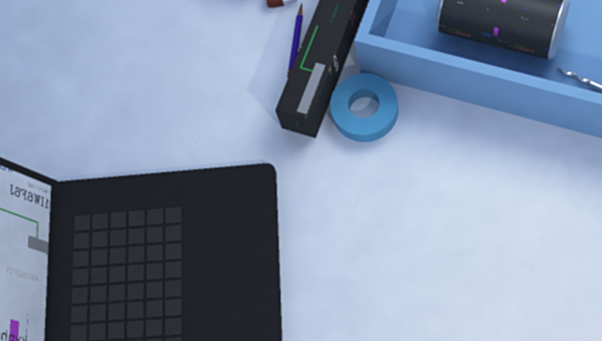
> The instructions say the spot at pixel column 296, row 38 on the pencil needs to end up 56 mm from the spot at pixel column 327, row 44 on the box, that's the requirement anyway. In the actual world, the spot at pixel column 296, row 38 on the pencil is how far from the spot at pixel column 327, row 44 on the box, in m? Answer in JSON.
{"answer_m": 0.063}
